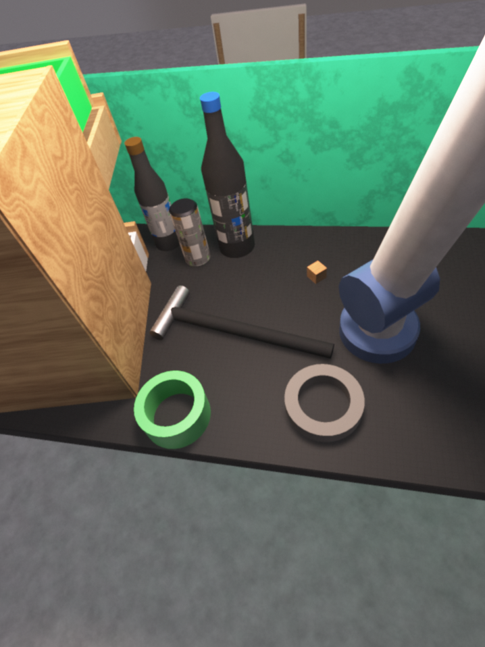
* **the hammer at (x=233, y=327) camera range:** 0.688 m
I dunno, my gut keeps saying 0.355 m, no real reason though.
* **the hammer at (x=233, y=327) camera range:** 0.688 m
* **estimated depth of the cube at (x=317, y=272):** 0.737 m
